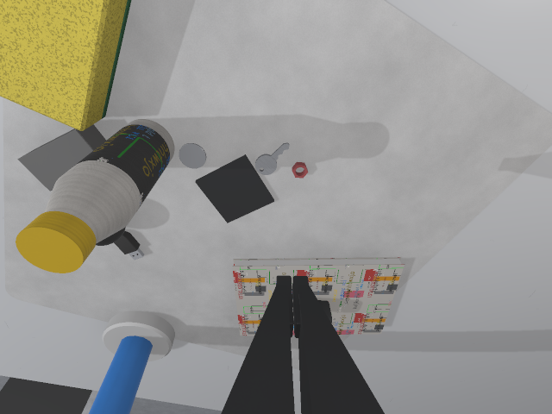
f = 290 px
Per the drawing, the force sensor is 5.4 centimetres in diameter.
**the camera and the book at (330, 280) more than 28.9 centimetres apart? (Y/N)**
Y.

